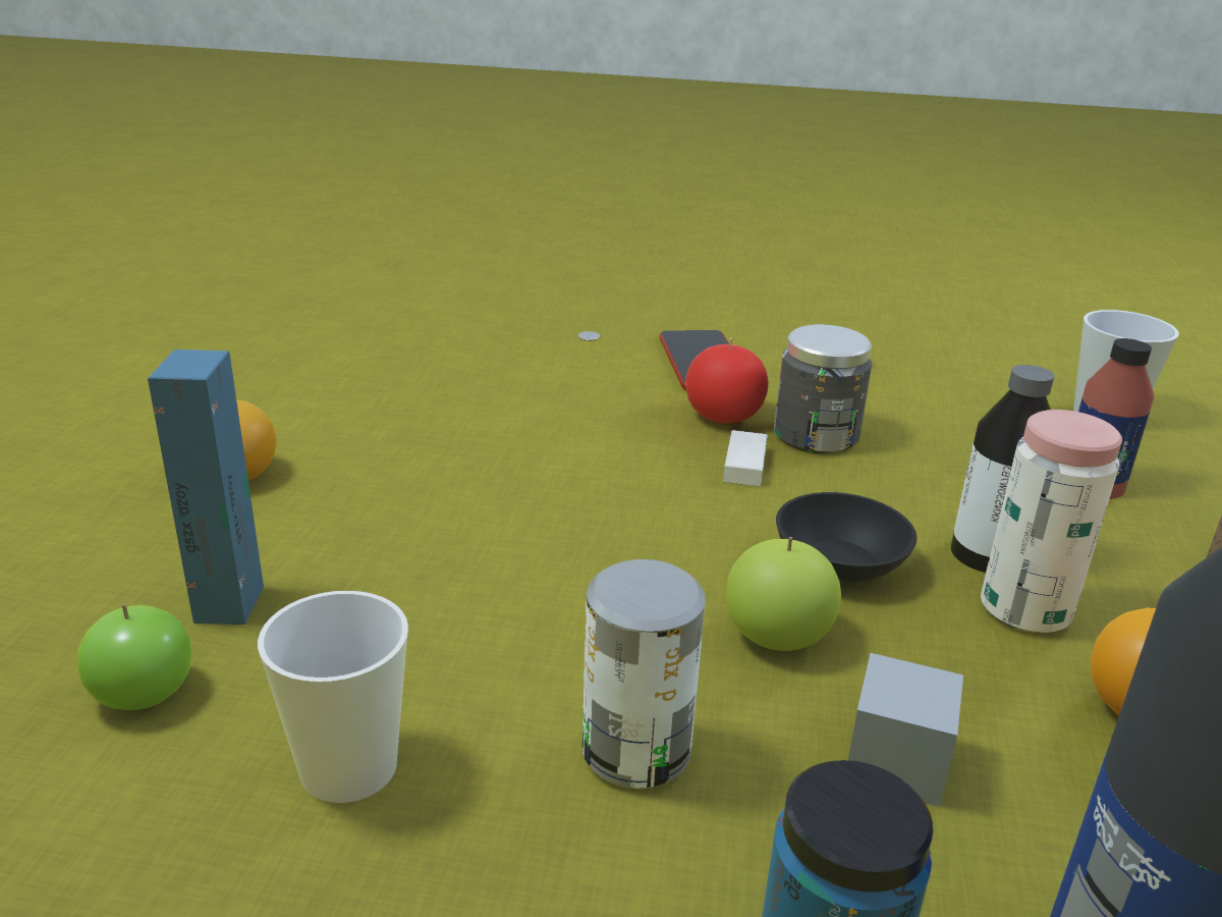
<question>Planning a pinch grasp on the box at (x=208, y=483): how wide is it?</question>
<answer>Approximately 0.052 m</answer>
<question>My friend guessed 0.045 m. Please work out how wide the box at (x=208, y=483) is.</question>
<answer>Approximately 0.052 m</answer>
